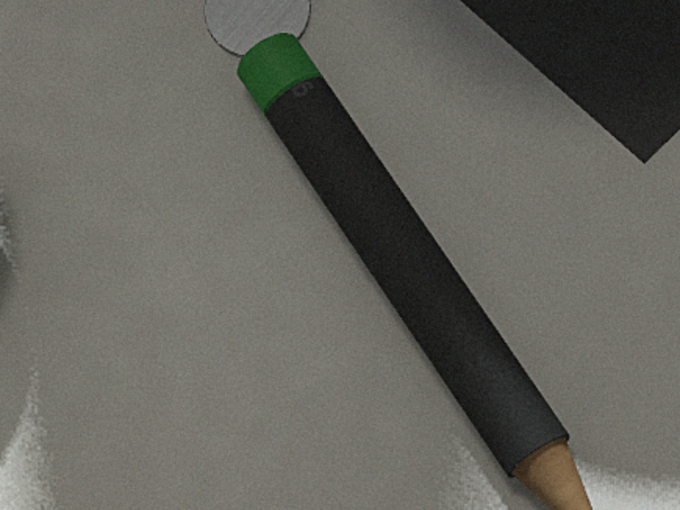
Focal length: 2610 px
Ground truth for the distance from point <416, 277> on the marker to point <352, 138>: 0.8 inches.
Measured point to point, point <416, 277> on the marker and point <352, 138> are 0.8 inches apart.
